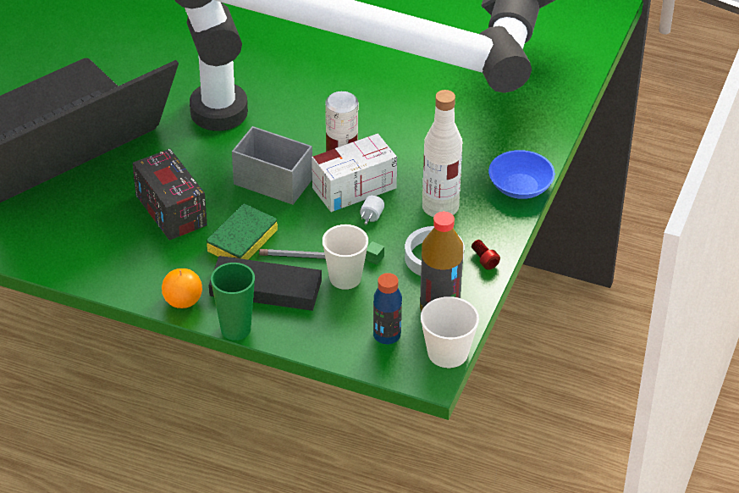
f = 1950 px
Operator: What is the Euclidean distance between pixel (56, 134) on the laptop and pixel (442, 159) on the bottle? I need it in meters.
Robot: 0.61 m
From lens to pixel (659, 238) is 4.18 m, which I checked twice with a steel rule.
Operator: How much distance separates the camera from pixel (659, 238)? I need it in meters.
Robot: 4.18 m
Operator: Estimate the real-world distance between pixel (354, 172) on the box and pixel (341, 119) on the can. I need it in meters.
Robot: 0.09 m
